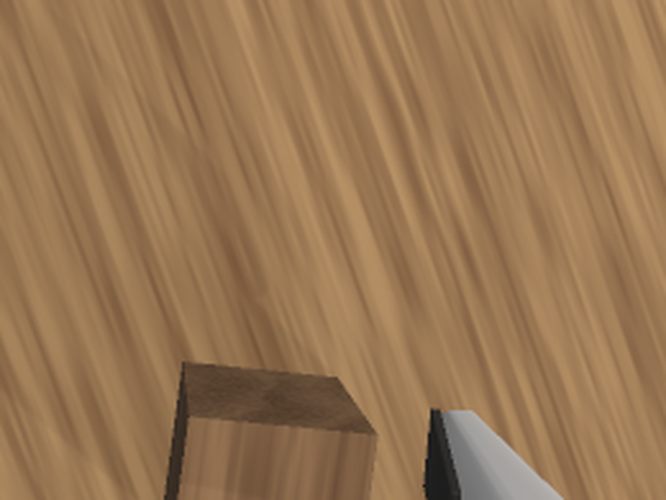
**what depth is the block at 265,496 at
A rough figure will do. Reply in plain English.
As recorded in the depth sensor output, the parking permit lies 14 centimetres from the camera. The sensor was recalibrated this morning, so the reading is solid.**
Measured from the camera, the block at 265,496 is 12 centimetres away.

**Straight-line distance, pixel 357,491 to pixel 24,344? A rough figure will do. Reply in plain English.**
A straight line from pixel 357,491 to pixel 24,344 would be 6 centimetres long.

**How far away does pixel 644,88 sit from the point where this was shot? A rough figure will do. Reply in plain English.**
Along the camera's viewing axis, pixel 644,88 is 15 centimetres out.

